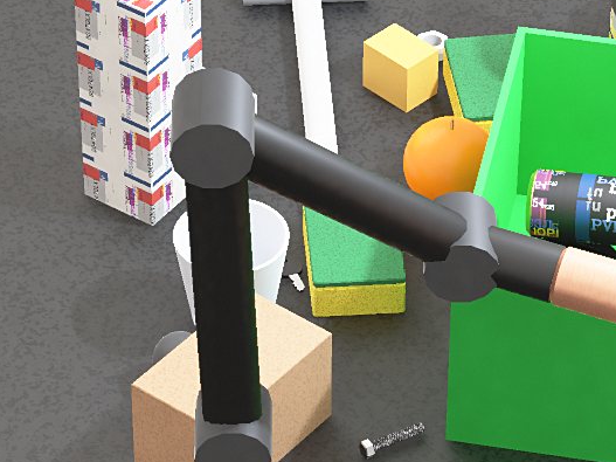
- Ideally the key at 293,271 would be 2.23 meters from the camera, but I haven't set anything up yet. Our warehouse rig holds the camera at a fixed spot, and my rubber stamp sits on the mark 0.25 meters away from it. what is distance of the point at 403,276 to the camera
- ~2.75 meters
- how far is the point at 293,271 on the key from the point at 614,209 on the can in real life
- ~0.28 meters
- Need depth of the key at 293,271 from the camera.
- ~2.8 meters
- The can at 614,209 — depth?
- ~2.68 meters
